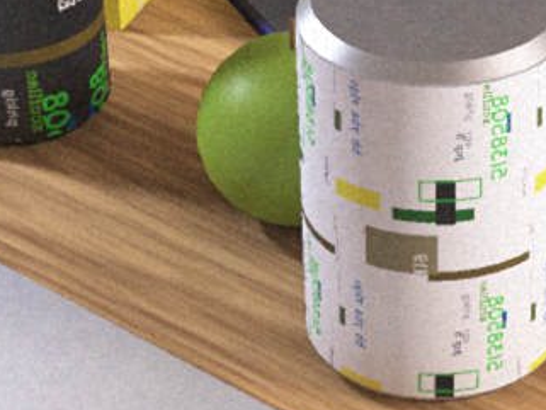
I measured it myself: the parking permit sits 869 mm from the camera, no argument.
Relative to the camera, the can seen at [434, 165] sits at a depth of 578 mm.
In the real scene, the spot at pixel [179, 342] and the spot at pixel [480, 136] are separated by 126 mm, point to point.
